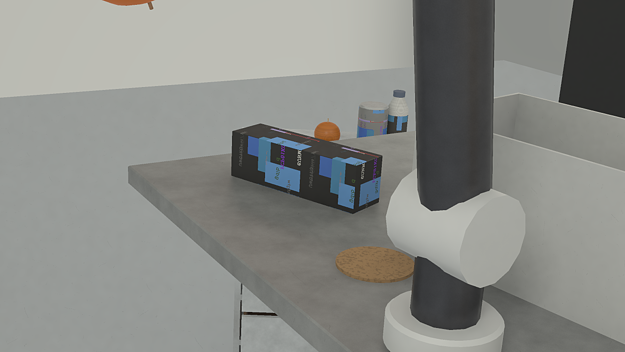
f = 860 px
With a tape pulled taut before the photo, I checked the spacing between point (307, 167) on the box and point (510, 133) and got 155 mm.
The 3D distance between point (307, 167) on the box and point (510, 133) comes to 155 mm.
